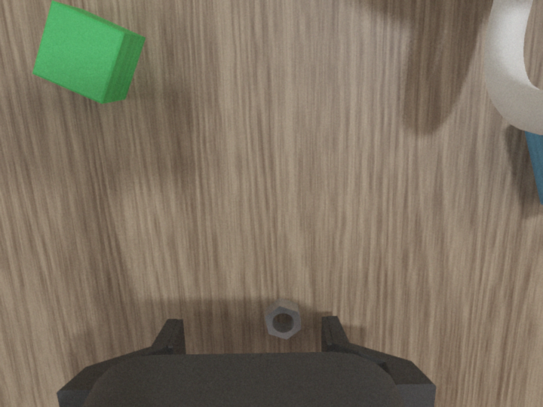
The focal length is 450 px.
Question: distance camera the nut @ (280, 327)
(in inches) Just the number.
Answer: 7

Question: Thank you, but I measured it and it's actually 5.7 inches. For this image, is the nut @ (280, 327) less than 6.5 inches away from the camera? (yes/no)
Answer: yes

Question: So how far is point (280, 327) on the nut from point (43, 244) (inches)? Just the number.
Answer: 3.1

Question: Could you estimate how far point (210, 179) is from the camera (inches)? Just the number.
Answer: 5.3

